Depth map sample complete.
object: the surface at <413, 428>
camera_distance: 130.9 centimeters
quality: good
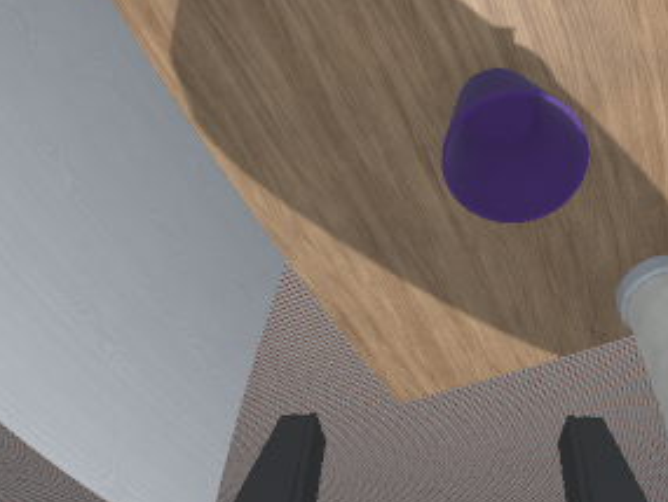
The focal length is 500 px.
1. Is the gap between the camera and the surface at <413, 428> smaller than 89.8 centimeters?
No.
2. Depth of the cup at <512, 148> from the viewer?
26.8 centimeters.
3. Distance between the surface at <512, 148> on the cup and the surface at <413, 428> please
118.3 centimeters.
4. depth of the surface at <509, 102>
26.2 centimeters.
